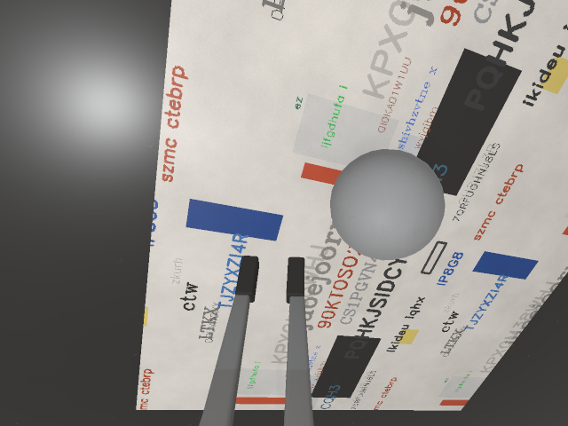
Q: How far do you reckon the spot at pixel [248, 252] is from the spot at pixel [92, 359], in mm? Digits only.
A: 160
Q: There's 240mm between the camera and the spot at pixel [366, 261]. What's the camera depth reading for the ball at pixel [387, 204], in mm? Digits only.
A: 149
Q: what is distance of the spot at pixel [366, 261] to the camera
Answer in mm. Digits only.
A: 240
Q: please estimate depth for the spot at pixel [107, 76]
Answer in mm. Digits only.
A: 168
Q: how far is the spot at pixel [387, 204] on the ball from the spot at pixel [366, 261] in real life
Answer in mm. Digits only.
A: 102
